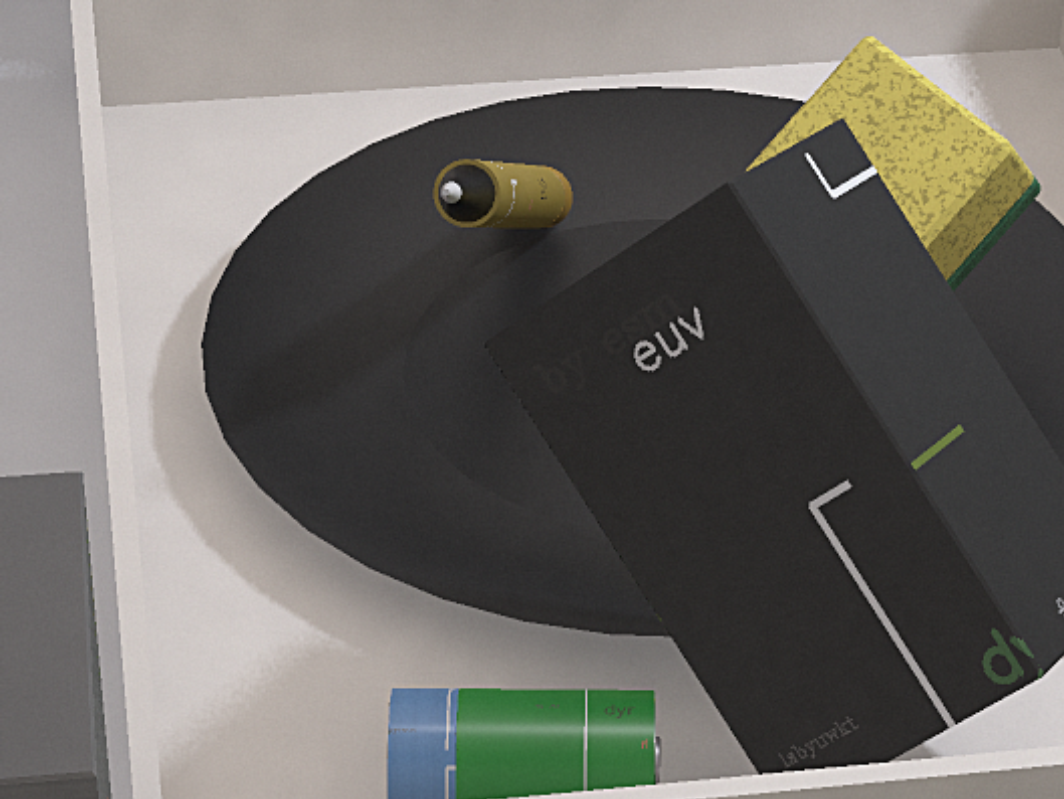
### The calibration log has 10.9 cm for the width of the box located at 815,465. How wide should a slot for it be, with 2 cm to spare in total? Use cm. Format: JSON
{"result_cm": 12.9}

